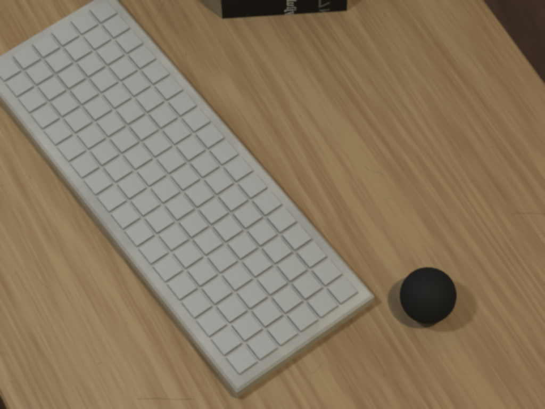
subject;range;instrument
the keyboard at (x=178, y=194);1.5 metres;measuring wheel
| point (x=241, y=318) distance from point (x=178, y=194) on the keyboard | 0.14 metres. |
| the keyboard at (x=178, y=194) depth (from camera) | 1.5 metres. |
